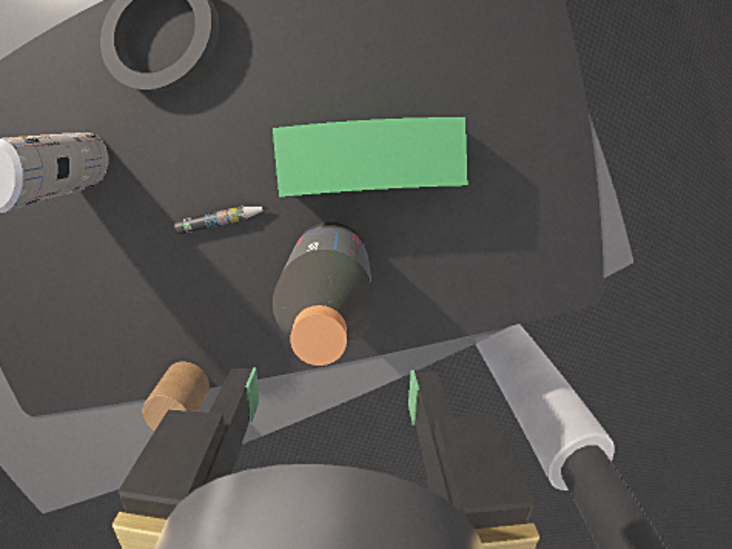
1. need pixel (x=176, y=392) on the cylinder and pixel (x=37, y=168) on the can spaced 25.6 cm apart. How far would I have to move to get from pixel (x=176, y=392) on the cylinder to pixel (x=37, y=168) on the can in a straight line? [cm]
22.6
